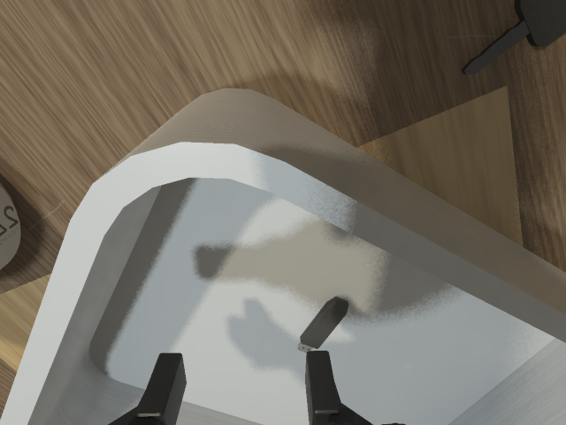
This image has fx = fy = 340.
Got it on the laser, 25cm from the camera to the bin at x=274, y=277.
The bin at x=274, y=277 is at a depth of 25cm.
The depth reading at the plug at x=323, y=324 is 26.4cm.
